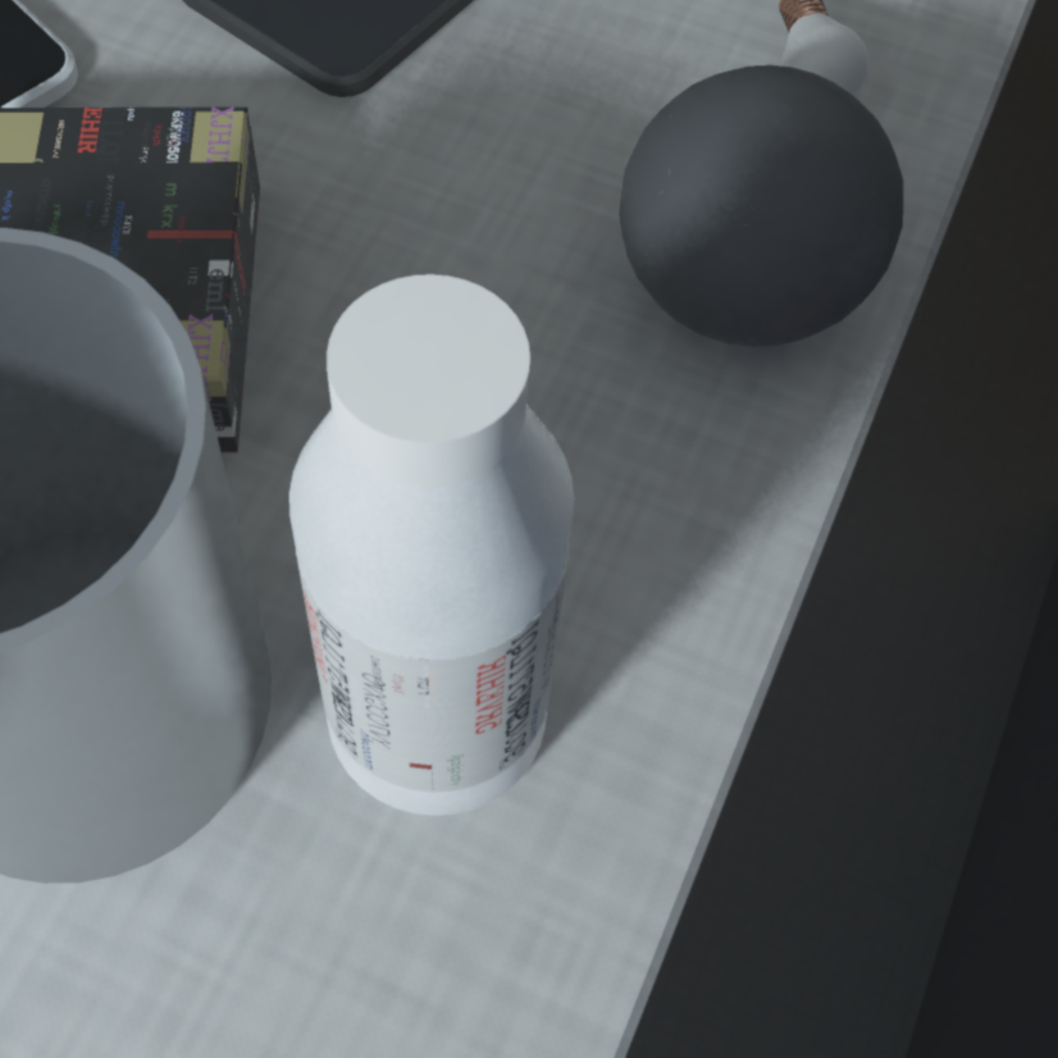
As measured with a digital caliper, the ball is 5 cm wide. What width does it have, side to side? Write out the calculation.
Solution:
Physical span ~ 5.0 cm (from the question)
Answer: 5.0 cm
